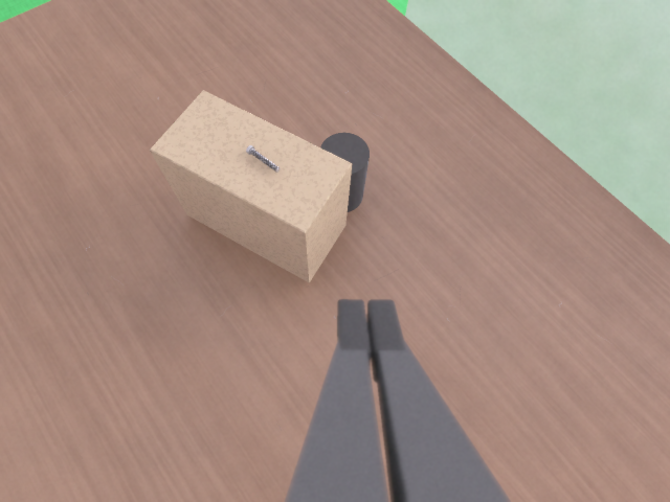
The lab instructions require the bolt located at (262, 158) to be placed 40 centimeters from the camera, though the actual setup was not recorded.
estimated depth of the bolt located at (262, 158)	31.1 centimeters
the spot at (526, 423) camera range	34.4 centimeters
